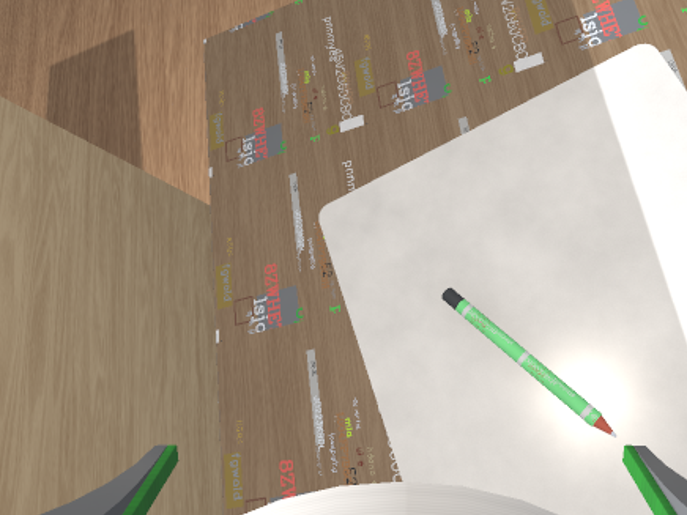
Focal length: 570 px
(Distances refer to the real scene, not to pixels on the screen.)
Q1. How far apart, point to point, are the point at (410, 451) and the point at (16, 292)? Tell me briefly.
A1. About 47.2 centimeters apart.

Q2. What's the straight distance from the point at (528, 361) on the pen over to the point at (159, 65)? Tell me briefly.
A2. Close to 195.8 centimeters.

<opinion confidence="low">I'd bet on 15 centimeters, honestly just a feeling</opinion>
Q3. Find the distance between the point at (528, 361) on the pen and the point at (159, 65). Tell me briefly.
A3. Close to 195.8 centimeters.

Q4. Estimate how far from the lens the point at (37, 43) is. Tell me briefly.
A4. 236.6 centimeters.

